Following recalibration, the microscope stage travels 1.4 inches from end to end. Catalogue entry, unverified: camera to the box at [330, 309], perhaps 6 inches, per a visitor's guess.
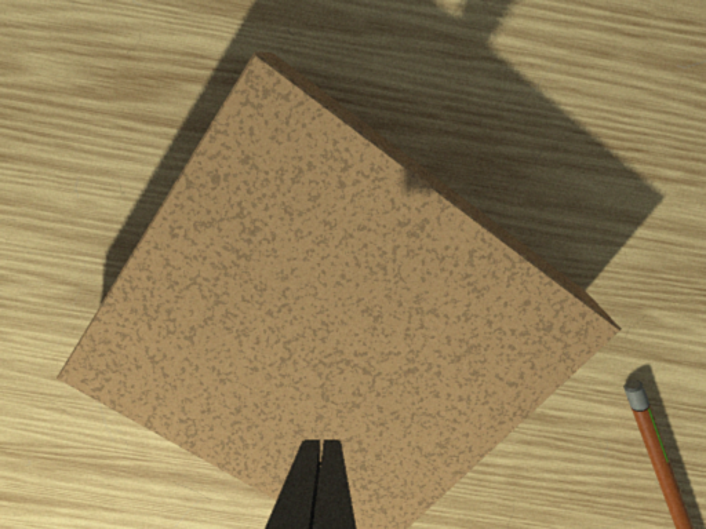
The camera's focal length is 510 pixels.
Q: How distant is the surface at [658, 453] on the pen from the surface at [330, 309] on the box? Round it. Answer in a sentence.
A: Measured in 3D, the distance from the surface at [330, 309] on the box to the surface at [658, 453] on the pen is 6 inches.
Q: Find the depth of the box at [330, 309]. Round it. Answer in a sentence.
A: The box at [330, 309] has a depth from the camera of 7 inches.
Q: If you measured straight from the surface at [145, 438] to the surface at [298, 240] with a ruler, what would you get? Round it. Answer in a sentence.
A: A string stretched from the surface at [145, 438] to the surface at [298, 240] would measure 5 inches.
